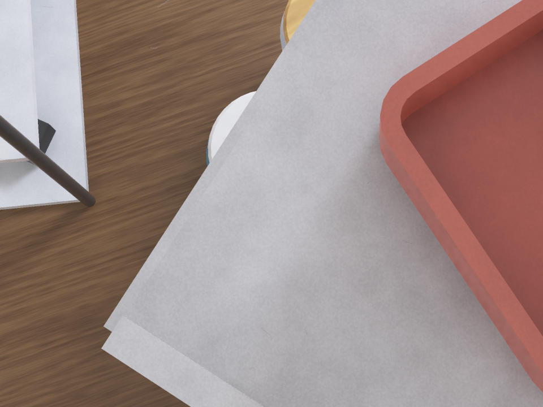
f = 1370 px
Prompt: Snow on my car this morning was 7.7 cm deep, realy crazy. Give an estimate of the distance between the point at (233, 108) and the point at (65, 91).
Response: about 18.5 cm

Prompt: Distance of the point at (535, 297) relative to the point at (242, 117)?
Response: about 11.2 cm

